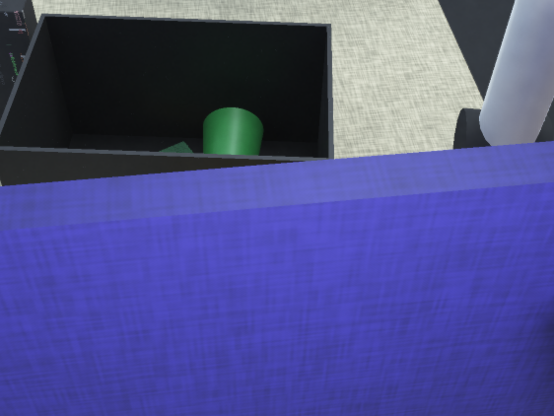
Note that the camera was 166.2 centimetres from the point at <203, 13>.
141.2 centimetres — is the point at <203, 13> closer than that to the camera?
no
